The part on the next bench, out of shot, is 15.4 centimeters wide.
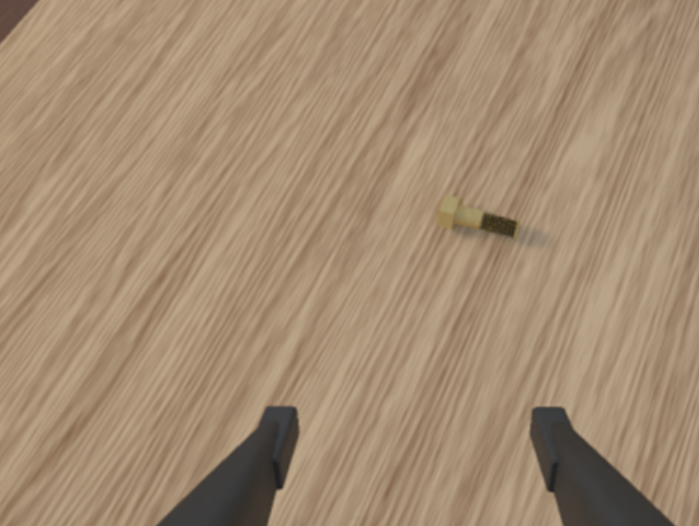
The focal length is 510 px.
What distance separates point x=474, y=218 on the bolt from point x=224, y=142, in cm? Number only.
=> 19.4
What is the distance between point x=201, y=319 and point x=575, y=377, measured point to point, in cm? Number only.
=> 22.3
